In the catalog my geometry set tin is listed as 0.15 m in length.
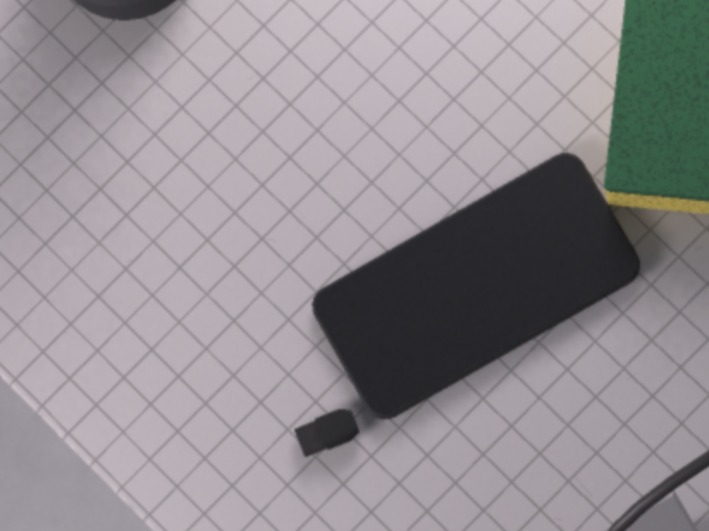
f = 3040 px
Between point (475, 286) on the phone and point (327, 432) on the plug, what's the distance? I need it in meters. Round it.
approx. 0.1 m

